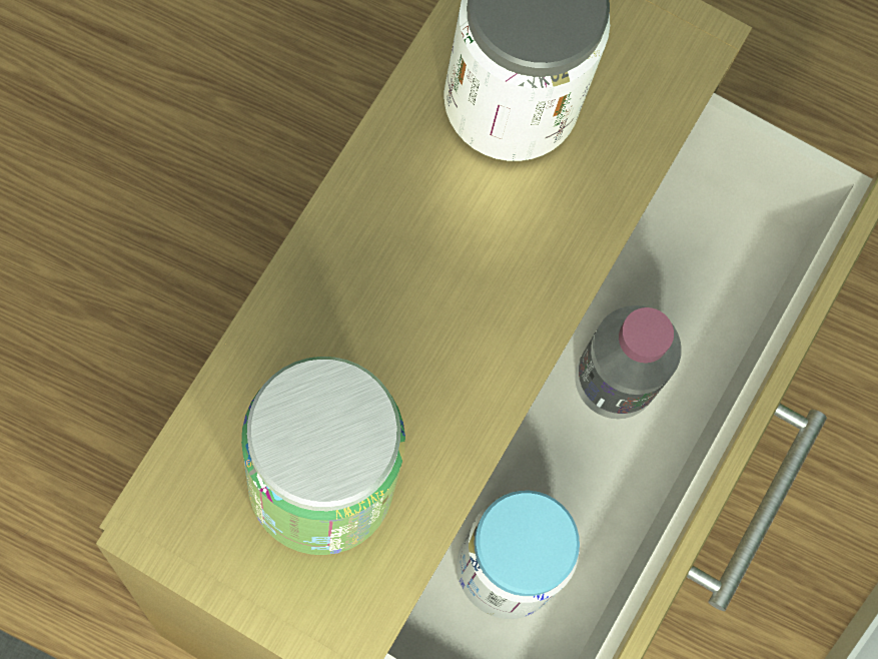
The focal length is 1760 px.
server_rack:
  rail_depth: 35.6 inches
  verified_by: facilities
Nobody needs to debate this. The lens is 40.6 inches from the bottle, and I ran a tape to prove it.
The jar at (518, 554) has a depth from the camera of 38.7 inches.
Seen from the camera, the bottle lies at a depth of 40.6 inches.
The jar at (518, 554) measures 2.4 inches across.
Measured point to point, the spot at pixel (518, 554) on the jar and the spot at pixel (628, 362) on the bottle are 5.3 inches apart.
